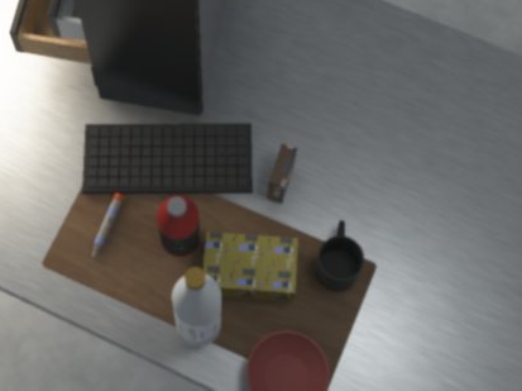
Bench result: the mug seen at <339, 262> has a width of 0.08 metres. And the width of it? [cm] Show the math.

Physical span ~ 8.0 cm (given)
No estimate is needed, so the answer is 8.0 cm.
